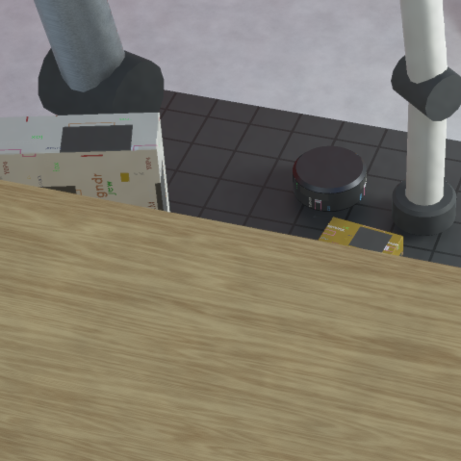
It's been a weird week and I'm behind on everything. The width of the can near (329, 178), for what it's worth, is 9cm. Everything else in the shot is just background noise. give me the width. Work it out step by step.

Physical span = 9.0 cm (given)
So the width is 9.0 cm.
